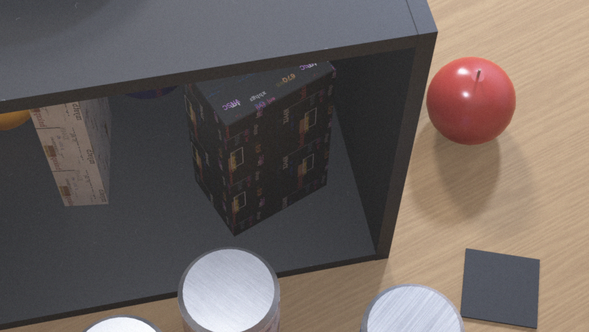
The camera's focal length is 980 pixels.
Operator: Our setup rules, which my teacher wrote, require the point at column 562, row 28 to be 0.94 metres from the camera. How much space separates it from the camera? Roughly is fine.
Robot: Approx. 0.98 metres.
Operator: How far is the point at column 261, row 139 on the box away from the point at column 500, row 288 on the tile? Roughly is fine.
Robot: Approx. 0.25 metres.
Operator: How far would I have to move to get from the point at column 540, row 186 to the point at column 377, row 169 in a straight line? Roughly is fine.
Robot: Approx. 0.19 metres.
